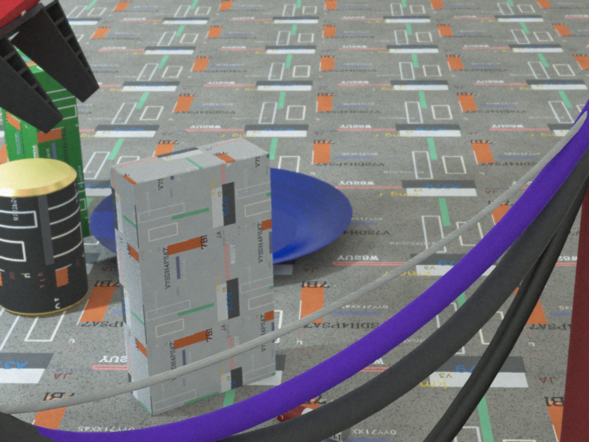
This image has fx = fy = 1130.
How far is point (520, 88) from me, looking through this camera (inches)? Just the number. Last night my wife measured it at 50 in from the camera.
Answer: 50
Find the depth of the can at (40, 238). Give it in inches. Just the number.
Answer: 30.4
